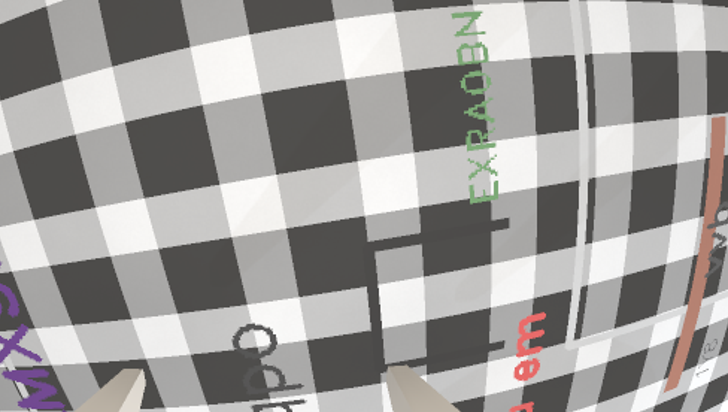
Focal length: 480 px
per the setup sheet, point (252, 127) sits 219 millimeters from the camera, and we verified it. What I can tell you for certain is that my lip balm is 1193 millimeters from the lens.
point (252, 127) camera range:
219 millimeters
